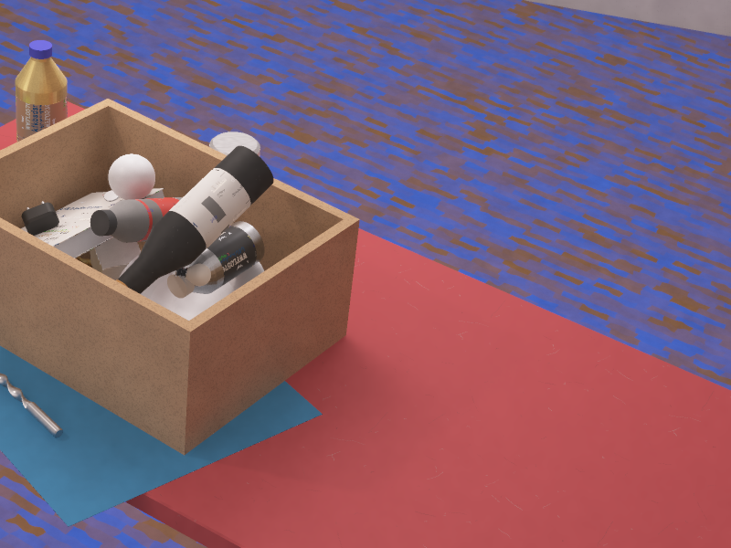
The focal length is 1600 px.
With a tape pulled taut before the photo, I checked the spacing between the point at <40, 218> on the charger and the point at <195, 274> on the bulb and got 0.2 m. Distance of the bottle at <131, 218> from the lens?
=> Approximately 1.65 m
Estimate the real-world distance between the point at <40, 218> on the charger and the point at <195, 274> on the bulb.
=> 0.2 m
